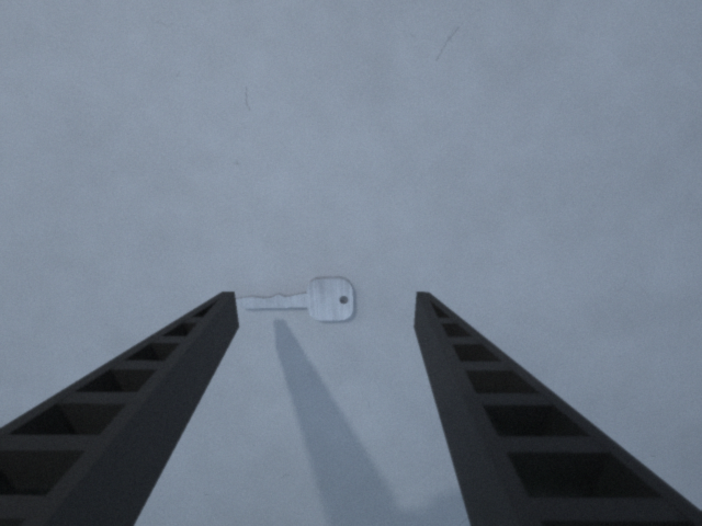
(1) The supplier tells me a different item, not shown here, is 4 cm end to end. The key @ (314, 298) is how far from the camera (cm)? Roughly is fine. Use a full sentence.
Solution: The distance between the lens and the key @ (314, 298) is 15 cm.
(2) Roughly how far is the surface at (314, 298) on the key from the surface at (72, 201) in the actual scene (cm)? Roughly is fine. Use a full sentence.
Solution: The surface at (314, 298) on the key and the surface at (72, 201) are 11 cm apart.
